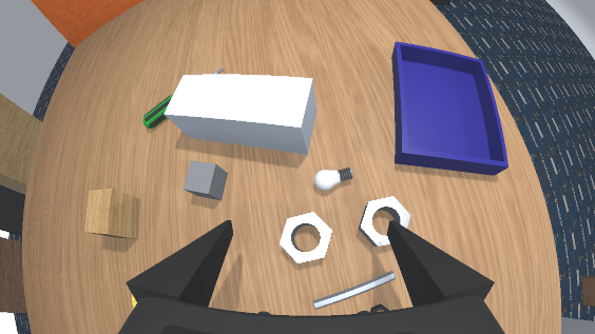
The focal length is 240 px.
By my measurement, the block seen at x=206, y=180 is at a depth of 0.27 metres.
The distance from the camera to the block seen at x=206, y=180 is 0.27 metres.
